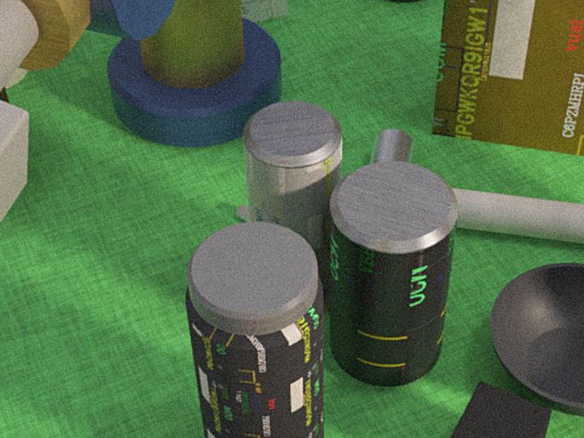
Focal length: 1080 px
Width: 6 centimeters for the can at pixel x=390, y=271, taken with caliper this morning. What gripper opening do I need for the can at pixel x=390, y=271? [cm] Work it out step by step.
Real size = 6.0 cm (as stated)
So the width is 6.0 cm.
